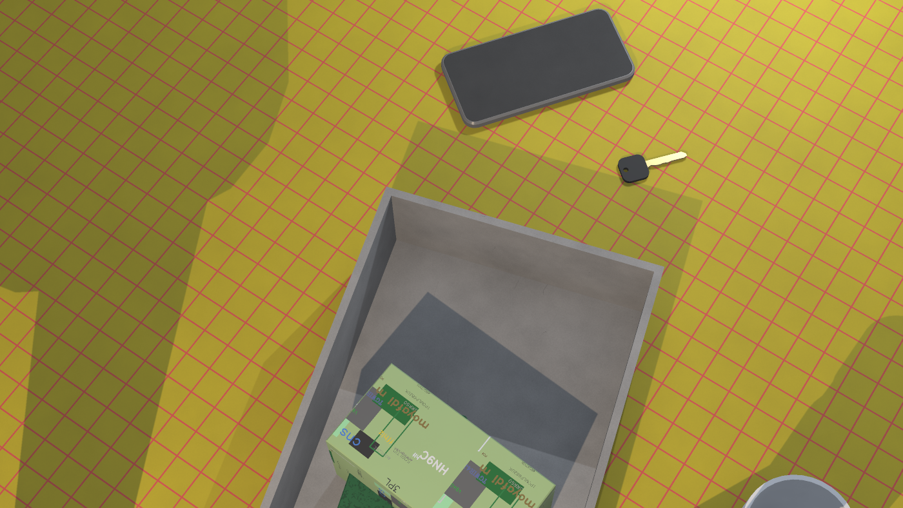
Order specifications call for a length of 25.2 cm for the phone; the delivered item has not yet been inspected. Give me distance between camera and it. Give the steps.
True size ~ 14.3 cm
Endpoints: (451, 94), (622, 41)
Size in pixels = sqrt((622 - 451)**2 + (94 - 41)**2) = 179 px
Focal length ~ 1350 px
Depth = focal length * true size / size in pixels = 1350 * 14.3 / 179 = 107.8 cm
